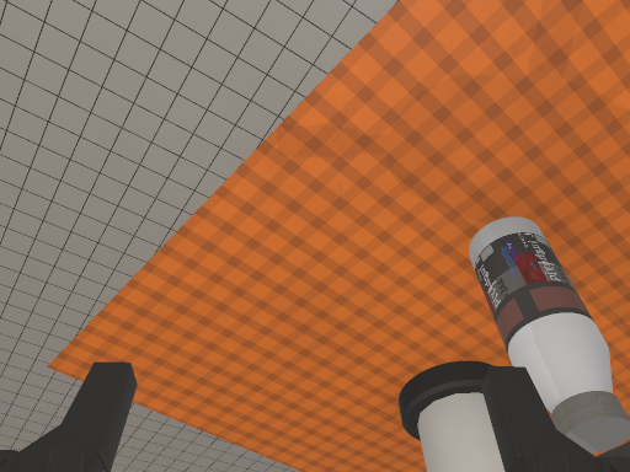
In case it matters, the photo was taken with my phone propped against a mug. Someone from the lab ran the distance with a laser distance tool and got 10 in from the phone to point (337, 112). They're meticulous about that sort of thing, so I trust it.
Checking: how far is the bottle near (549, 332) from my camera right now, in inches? That's 9.4 in.
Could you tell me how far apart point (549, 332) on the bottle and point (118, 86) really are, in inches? 8.6 in
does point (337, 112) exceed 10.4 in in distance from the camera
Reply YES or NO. NO
